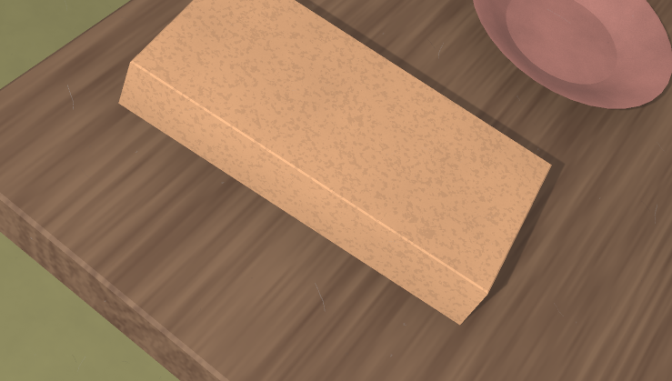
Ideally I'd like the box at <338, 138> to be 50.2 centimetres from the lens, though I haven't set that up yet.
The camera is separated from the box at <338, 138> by 57 centimetres.
